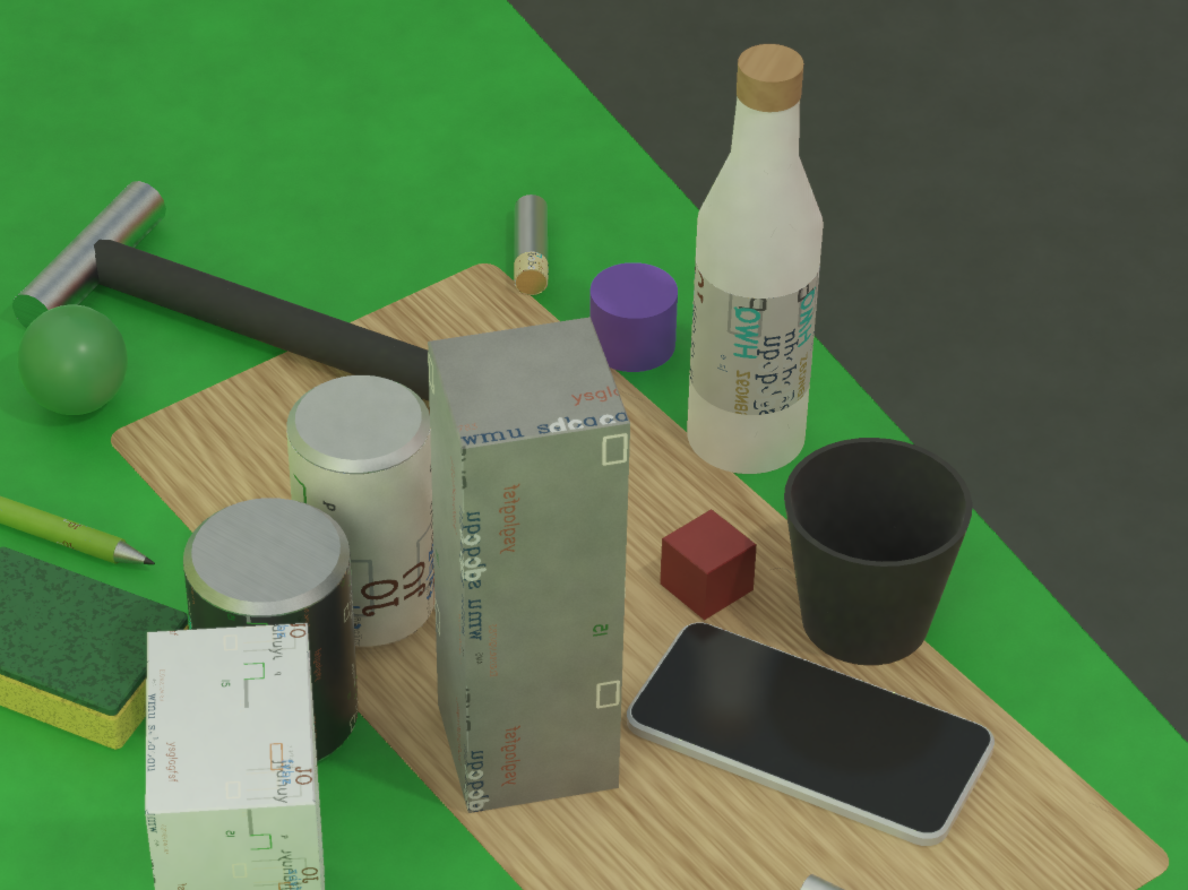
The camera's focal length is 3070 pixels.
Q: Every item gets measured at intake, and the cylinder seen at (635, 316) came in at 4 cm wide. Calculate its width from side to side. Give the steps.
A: Real size = 4.0 cm, as given
So the width is 4.0 cm.
